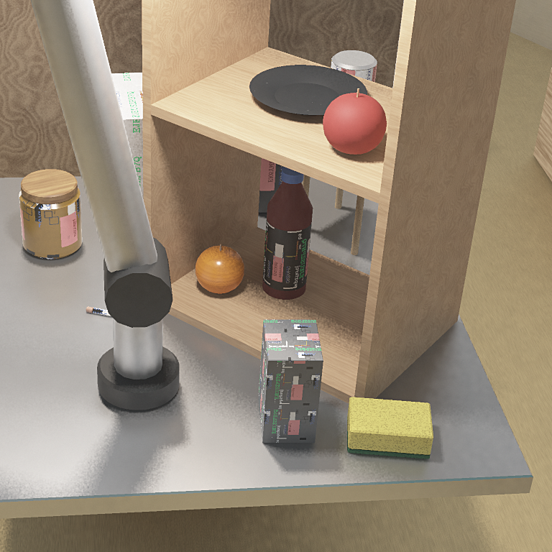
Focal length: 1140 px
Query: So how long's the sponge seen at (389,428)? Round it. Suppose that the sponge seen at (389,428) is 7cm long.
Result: 7cm
